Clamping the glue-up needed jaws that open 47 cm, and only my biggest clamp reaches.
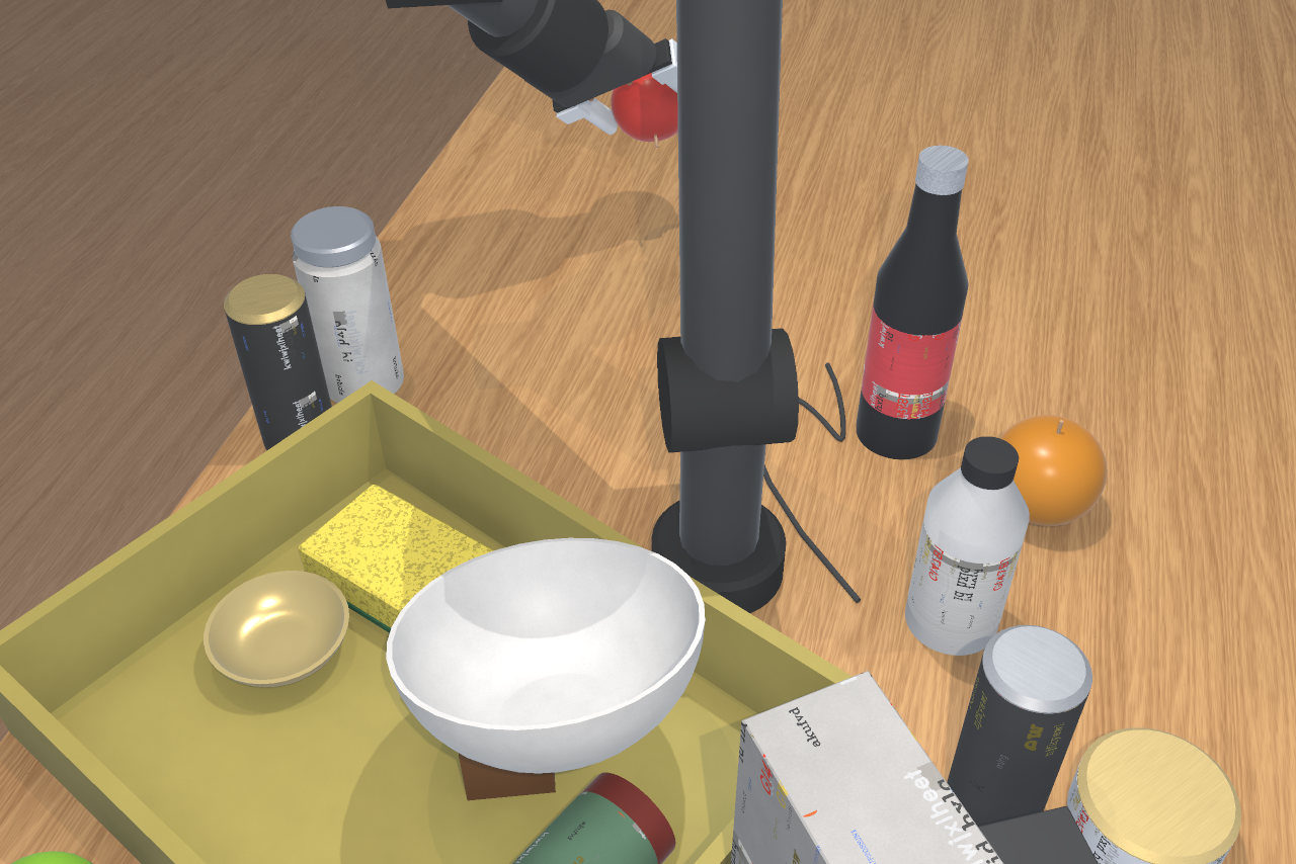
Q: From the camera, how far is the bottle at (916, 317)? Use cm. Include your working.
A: Real span ≈ 5.8 cm
Opposite edges: (874, 293), (963, 311)
Span in pixels = √((963 - 874)² + (311 - 293)²) = 91 px
Focal length ≈ 1290 px
Distance = focal length × real span / span in pixels = 1290 × 5.8 / 91 = 82.2 cm
